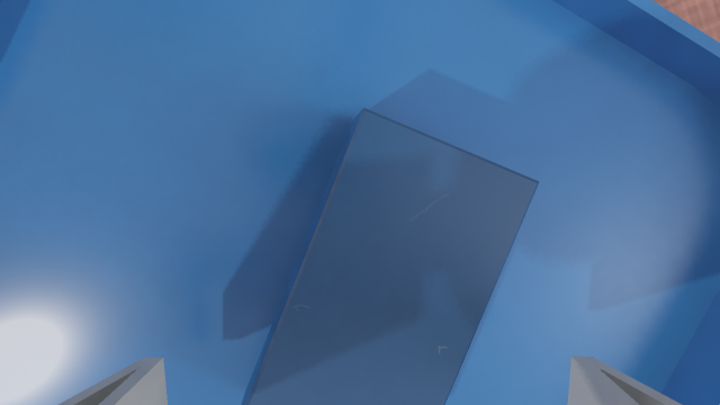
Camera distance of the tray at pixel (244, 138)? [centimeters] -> ~12.2 cm
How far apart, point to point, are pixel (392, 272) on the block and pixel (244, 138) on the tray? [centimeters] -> ~5.4 cm
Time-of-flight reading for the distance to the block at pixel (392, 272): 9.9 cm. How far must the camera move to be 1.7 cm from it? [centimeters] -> 8.2 cm
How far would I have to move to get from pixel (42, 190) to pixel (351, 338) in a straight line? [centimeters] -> ~8.8 cm
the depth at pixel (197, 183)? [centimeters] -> ~12.2 cm
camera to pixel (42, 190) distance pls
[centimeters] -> ~11.9 cm
